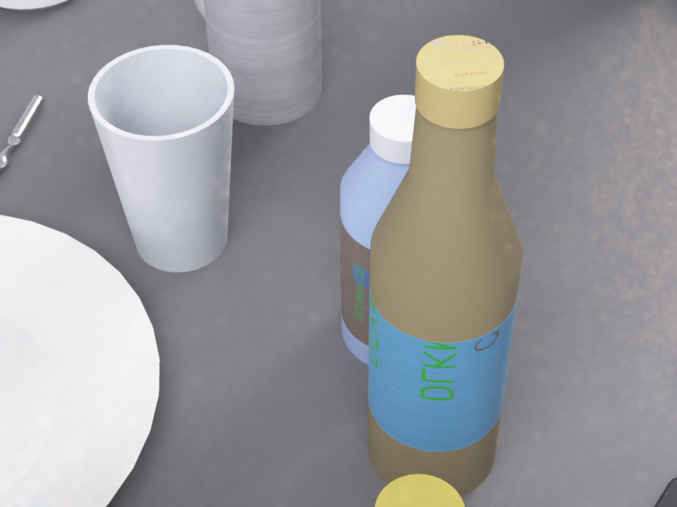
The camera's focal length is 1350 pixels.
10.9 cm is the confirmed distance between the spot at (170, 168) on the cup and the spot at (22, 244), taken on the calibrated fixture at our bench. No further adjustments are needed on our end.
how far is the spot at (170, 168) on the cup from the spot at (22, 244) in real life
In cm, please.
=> 10.9 cm
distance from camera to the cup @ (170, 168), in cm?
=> About 64.1 cm
